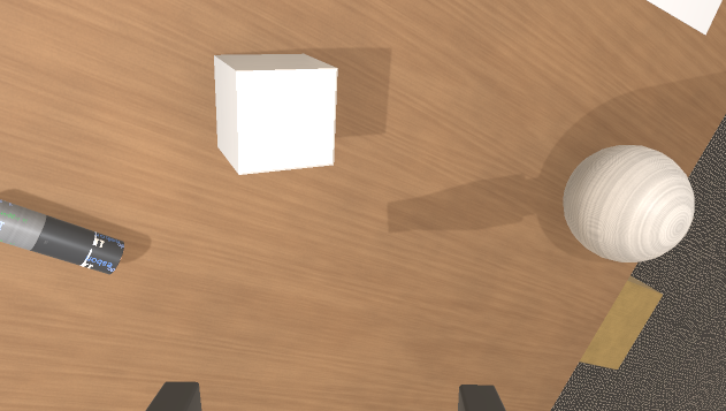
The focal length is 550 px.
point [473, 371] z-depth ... 0.37m
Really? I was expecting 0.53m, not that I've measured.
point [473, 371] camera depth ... 0.37m
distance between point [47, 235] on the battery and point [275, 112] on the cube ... 0.1m
